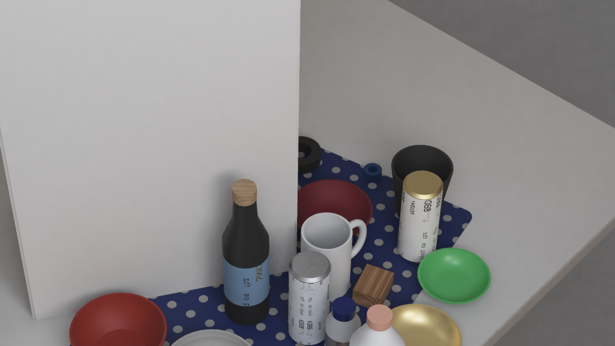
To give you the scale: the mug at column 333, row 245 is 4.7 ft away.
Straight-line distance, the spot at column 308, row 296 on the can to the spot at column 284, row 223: 0.3 ft.
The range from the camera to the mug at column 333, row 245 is 4.7 ft.
